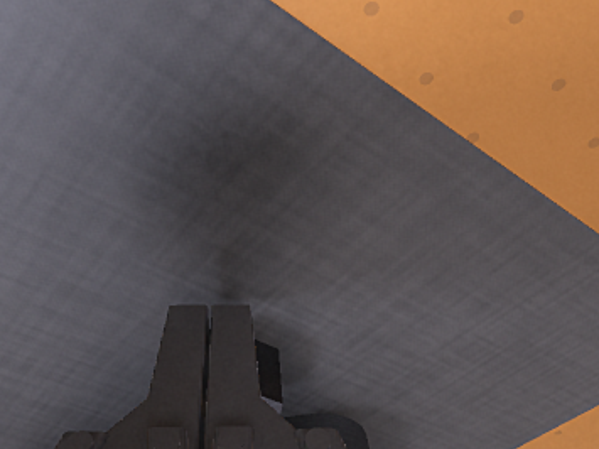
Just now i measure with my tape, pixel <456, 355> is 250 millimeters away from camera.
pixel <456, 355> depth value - 250 millimeters
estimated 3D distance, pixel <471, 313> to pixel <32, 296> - 152 millimeters
